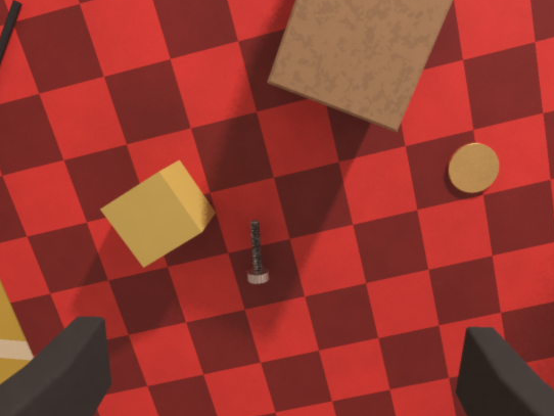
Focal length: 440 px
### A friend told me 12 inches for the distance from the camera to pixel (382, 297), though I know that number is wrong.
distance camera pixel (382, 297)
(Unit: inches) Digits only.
8

